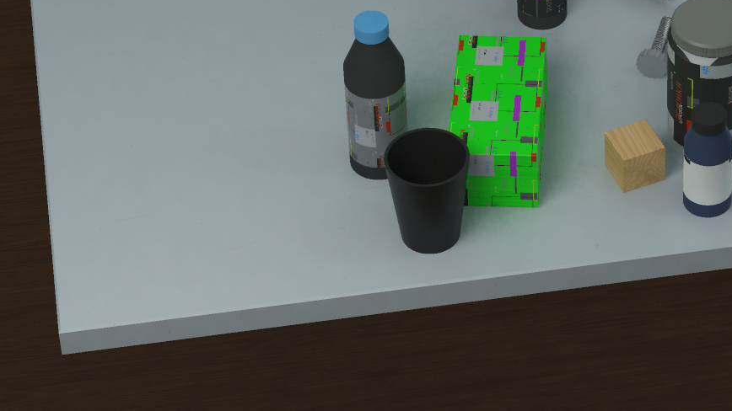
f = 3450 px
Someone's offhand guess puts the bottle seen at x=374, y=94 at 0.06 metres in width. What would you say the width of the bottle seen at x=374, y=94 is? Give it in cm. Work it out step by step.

Depth ≈ 299.4 cm
Edge pixels: (345, 97), (405, 93)
Size in the image = √((405 - 345)² + (97 - 93)²) = 60 px
Actual size = depth · size in the image / focal length = 299.4 · 60 / 3450 = 5.2 cm
